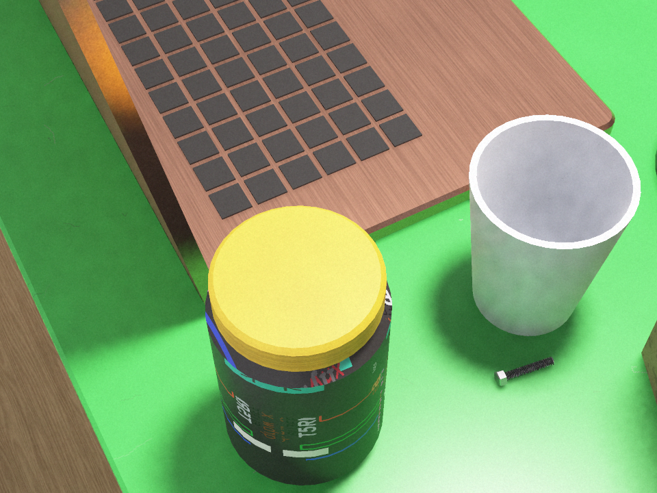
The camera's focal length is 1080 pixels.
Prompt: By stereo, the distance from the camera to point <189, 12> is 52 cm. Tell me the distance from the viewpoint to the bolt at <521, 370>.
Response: Approx. 41.8 cm.

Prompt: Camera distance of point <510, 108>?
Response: Approx. 48.6 cm.

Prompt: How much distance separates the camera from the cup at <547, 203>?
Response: Approx. 42.8 cm.

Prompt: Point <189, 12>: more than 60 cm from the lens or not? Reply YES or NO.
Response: NO.

